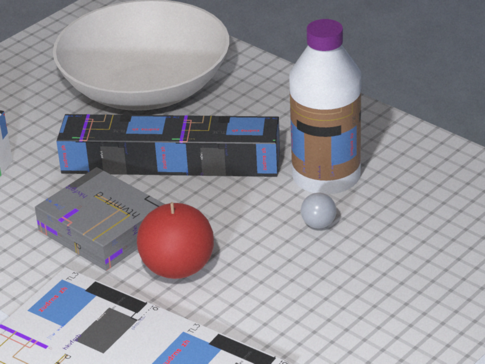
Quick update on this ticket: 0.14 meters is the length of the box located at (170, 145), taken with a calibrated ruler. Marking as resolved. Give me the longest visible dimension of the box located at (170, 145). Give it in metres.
0.14 meters

